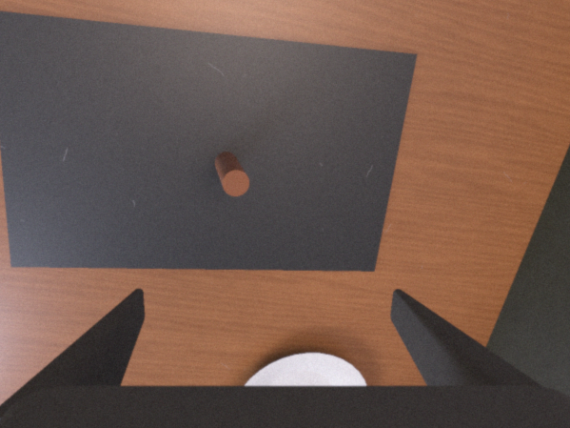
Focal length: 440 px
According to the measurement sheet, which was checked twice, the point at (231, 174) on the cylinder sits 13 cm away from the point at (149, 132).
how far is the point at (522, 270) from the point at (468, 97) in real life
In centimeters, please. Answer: It comes to 57 cm.
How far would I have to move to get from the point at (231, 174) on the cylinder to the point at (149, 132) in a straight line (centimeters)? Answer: It comes to 13 cm.
